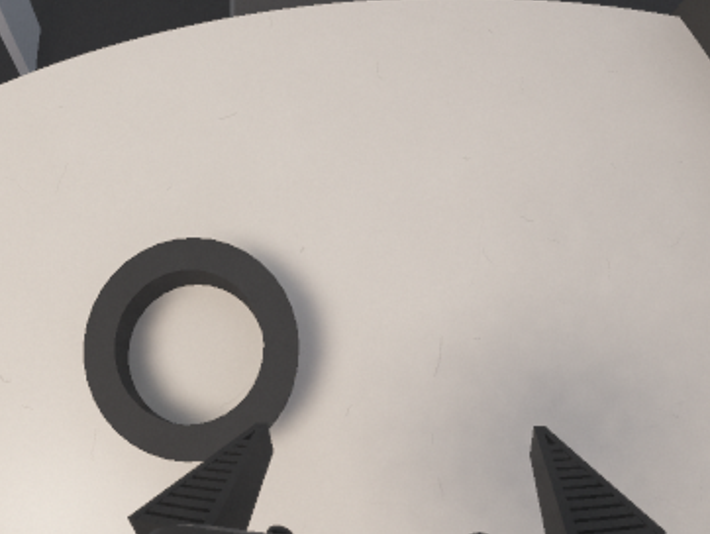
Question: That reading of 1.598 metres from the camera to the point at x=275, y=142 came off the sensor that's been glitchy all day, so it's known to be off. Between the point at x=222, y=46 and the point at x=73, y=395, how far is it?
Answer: Approx. 0.248 metres

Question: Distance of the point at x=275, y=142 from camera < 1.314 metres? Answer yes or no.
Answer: Yes

